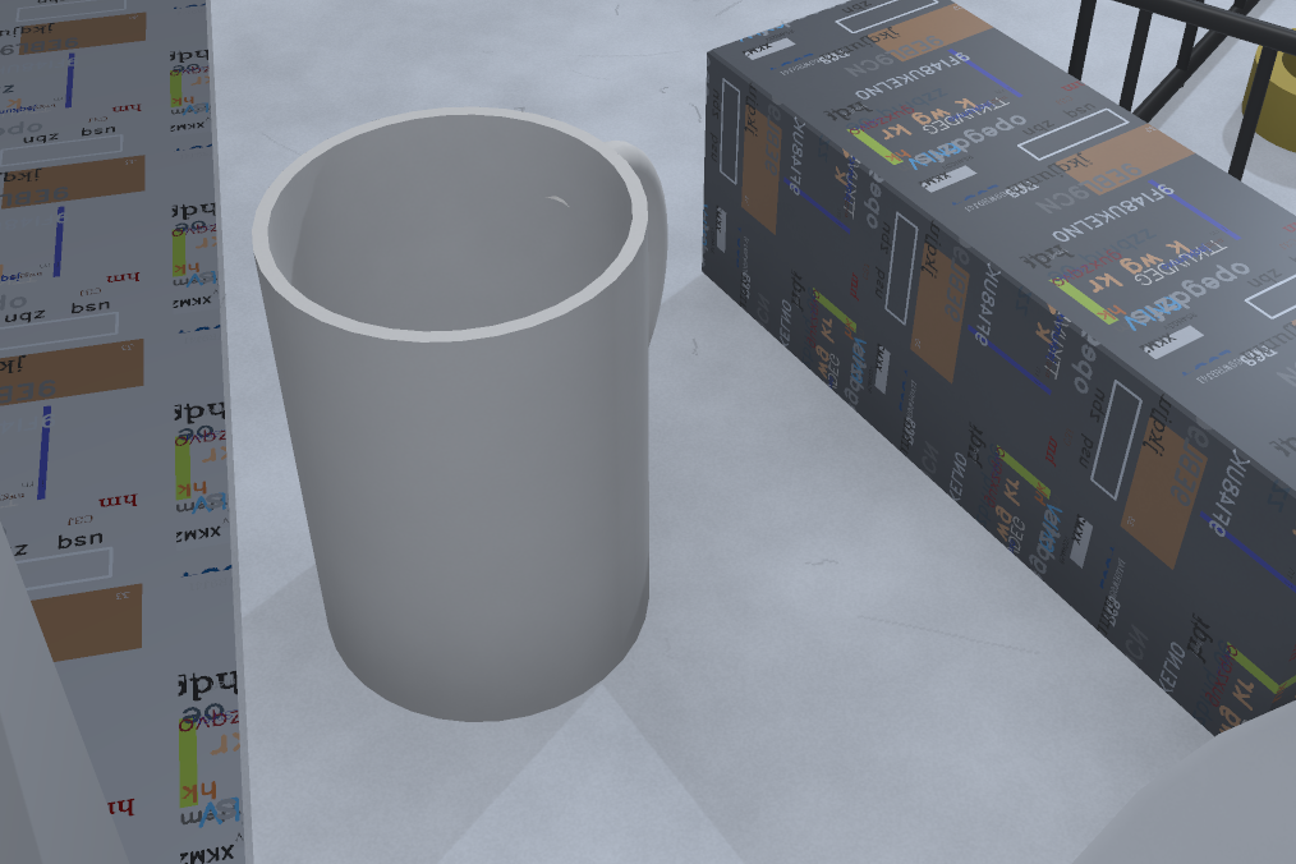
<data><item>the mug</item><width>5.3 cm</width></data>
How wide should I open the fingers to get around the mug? You said it's 5.3 cm.
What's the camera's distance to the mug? 22.9 cm from the camera.
